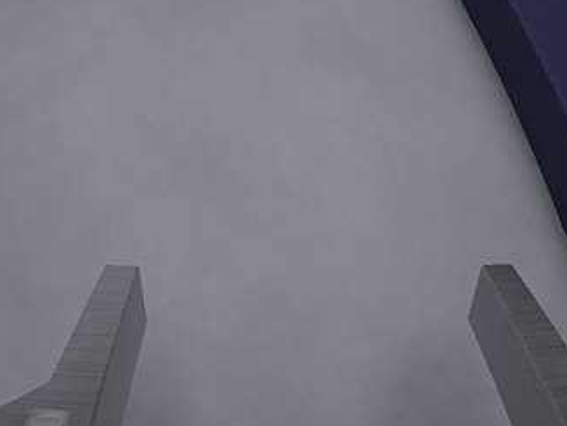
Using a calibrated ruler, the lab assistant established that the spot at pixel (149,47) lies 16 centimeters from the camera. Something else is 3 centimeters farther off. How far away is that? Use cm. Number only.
19
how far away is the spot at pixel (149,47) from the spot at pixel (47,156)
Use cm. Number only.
4.4
